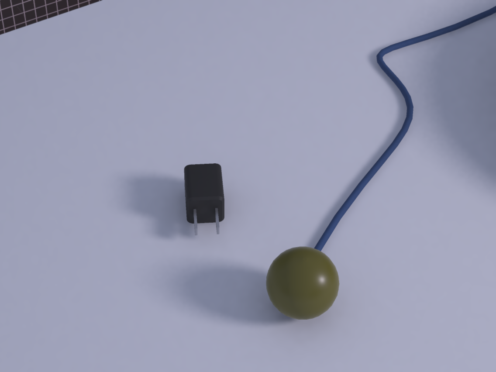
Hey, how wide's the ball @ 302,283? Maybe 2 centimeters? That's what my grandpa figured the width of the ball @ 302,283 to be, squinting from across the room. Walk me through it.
Distance ≈ 58.7 cm
Edges: (266, 282), (339, 282)
Span in the image = 339 - 266 = 73 px
Focal length ≈ 1090 px
Actual span = distance × span in the image / focal length = 58.7 × 73 / 1090 = 3.9 cm
